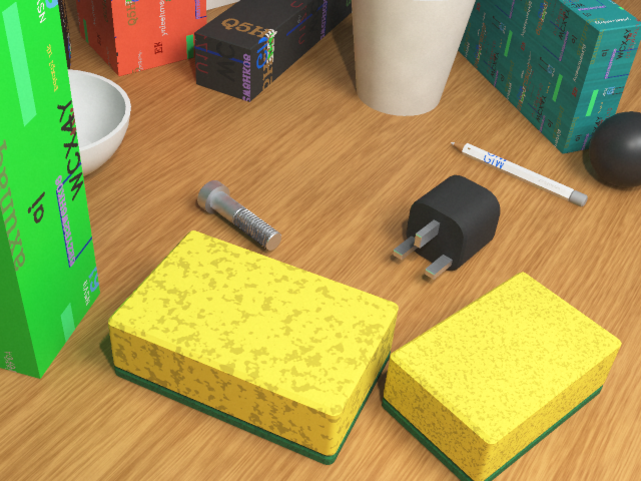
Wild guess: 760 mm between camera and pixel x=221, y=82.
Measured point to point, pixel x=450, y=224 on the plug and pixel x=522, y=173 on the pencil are 111 mm apart.
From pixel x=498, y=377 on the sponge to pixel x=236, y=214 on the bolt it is 183 mm.
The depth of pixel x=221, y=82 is 597 mm.
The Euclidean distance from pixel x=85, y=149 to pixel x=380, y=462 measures 240 mm.
